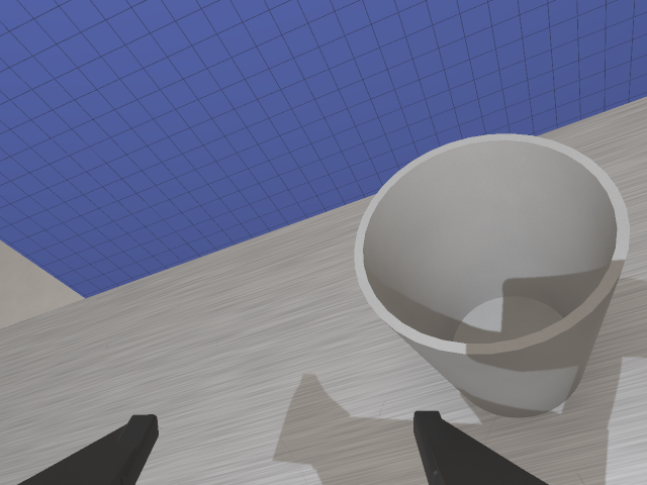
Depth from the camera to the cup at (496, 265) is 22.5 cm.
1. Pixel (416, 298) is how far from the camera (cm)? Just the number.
20.8
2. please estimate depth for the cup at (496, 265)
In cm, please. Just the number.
22.5
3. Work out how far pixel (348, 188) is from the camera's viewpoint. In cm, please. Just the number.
76.1
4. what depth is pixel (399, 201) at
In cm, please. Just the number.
19
